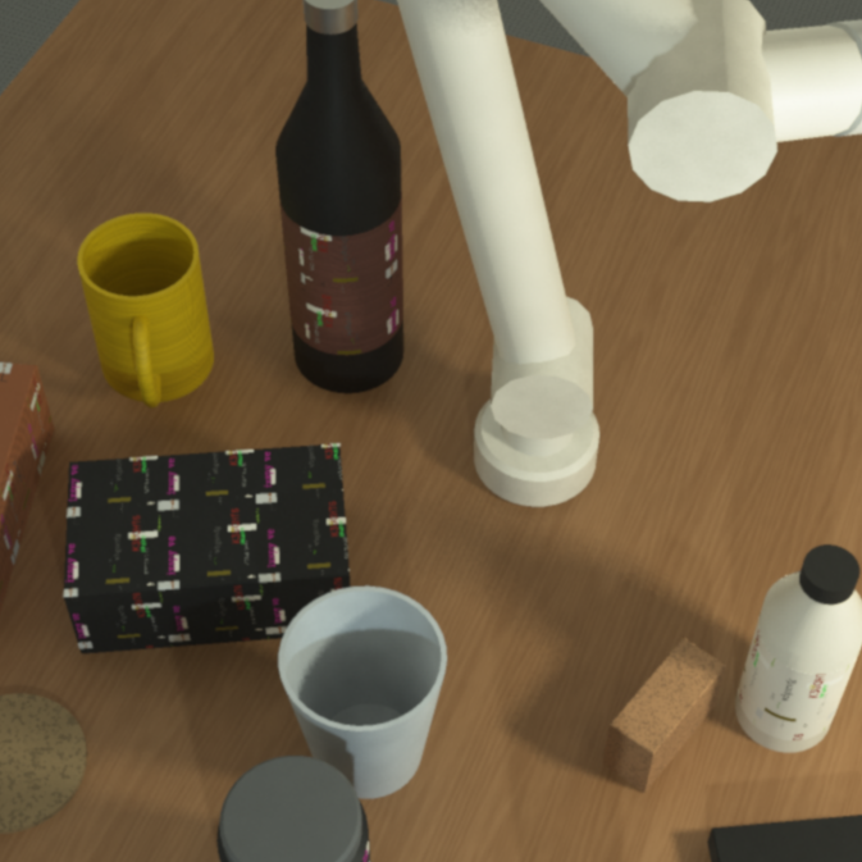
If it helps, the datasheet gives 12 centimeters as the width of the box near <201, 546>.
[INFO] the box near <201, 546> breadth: 12 centimeters
